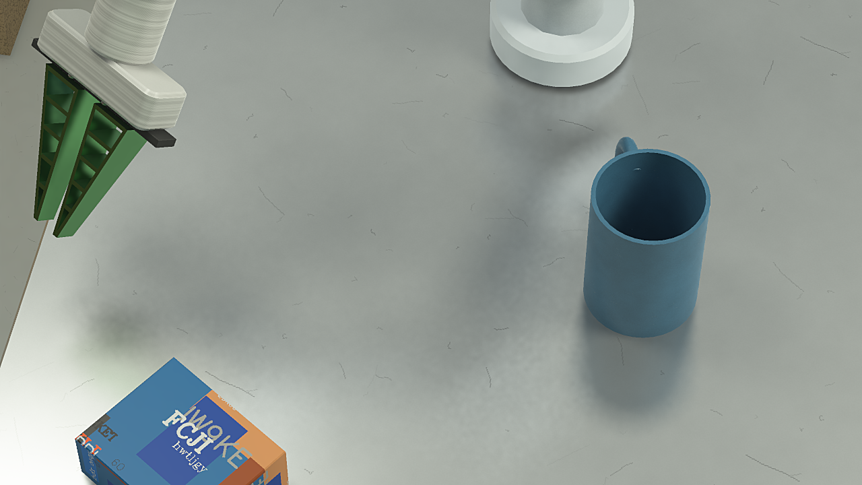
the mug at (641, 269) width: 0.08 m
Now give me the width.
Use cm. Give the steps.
Real size ≈ 8.0 cm (from the question)
So the width is 8.0 cm.
